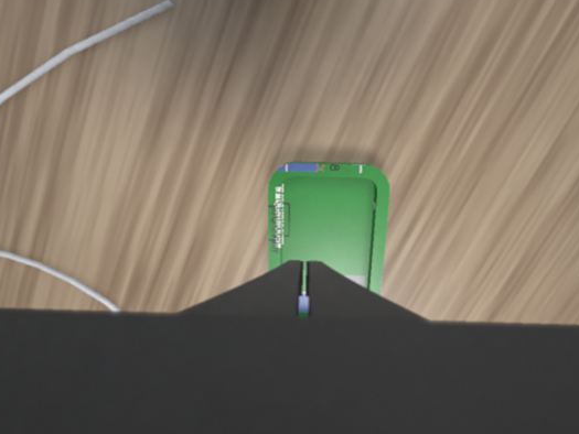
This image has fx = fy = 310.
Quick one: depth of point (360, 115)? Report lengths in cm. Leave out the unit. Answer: 15.9
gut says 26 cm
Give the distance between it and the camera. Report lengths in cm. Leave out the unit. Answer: 15.9
